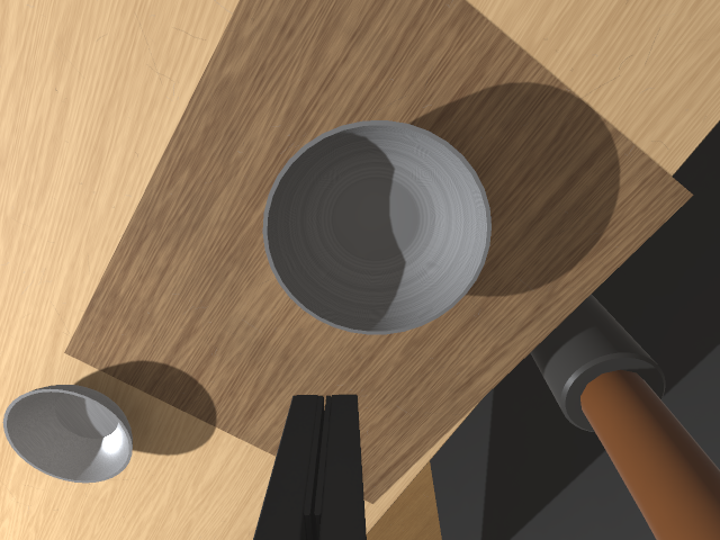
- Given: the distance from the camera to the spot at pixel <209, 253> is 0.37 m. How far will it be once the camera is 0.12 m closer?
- That would be 0.25 m.
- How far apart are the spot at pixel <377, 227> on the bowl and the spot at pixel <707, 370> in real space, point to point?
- I get 0.529 m.
